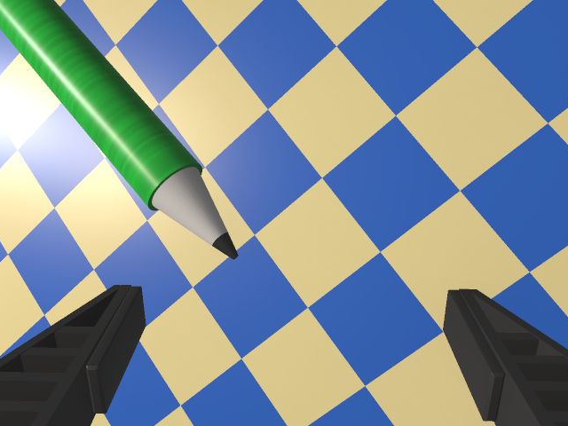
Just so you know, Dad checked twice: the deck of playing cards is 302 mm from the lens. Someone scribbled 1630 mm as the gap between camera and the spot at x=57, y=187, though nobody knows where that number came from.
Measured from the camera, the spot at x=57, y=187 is 153 mm away.
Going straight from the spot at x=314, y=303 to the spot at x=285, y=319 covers 9 mm.
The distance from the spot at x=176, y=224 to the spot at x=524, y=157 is 85 mm.
